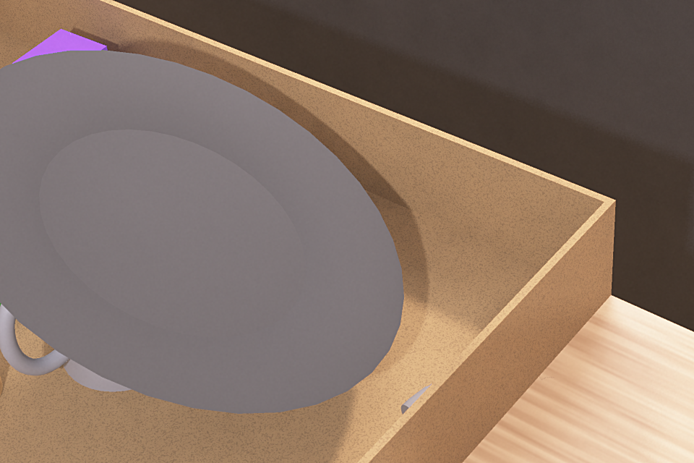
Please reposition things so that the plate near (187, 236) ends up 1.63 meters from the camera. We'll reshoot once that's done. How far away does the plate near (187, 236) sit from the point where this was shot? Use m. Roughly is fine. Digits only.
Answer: 0.8
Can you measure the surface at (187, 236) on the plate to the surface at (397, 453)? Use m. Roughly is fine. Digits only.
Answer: 0.17
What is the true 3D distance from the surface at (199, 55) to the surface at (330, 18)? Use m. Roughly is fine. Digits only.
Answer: 0.44
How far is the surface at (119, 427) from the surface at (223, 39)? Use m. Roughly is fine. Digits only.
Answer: 0.79
